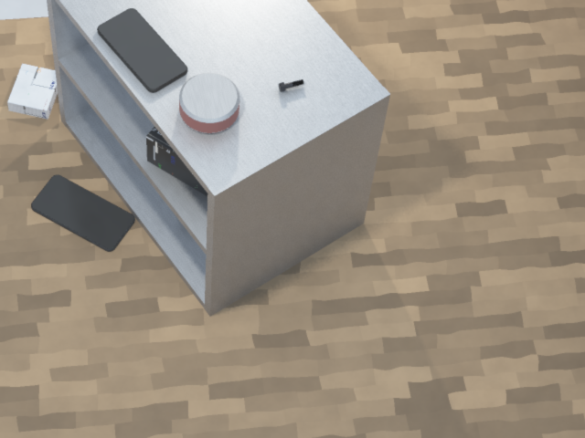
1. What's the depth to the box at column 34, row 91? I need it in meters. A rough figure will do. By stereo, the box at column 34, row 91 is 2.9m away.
2.9
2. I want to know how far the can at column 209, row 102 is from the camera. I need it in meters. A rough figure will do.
2.4
